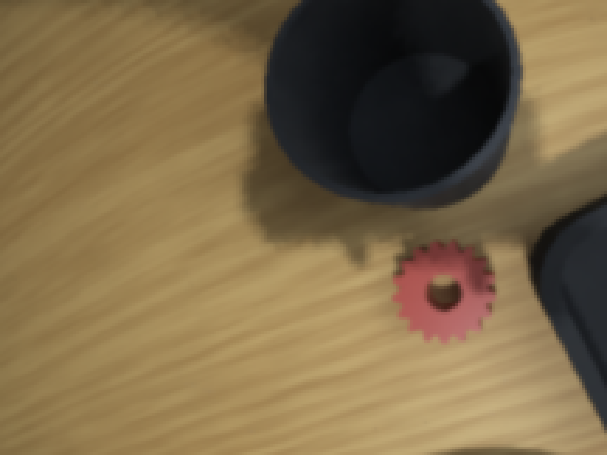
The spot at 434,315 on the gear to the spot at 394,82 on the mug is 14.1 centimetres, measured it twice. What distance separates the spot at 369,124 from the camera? The depth is 33.9 centimetres.
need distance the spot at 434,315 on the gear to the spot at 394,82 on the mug From what you told me, 14.1 centimetres.
